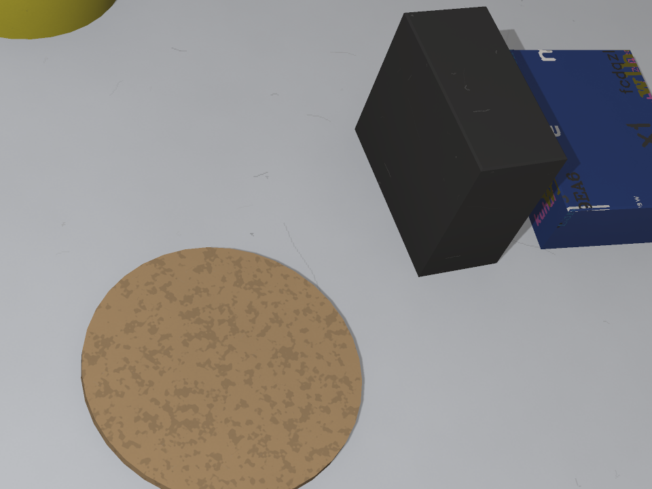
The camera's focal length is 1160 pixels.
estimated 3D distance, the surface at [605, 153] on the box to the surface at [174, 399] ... 0.217m
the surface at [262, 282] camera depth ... 0.451m
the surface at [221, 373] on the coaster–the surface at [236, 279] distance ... 0.042m
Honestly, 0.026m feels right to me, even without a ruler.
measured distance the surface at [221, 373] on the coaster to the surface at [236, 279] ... 0.042m
